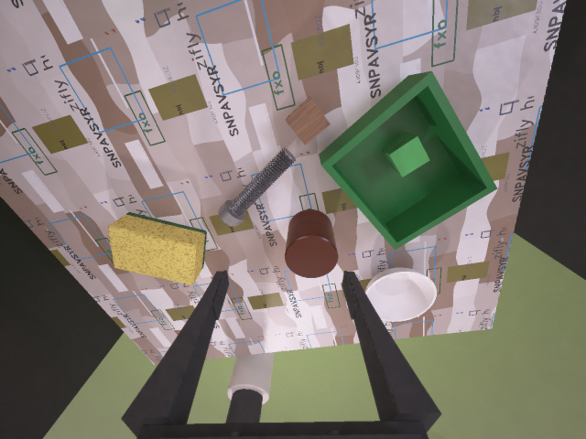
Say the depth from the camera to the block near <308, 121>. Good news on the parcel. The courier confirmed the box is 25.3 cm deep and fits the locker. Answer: About 21.5 cm.
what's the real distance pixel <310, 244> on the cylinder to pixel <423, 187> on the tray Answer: About 15.1 cm.
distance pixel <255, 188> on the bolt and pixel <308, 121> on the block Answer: About 9 cm.
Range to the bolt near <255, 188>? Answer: About 25.7 cm.
